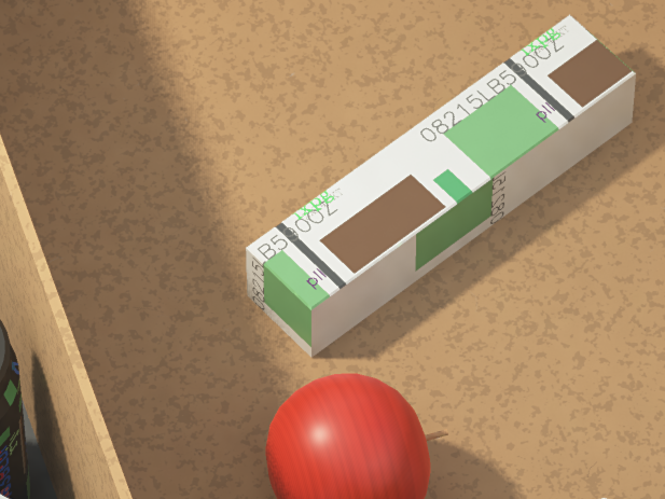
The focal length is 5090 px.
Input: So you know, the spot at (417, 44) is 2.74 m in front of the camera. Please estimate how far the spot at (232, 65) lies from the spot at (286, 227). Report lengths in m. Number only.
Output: 0.15
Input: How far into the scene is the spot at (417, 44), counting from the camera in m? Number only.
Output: 2.74
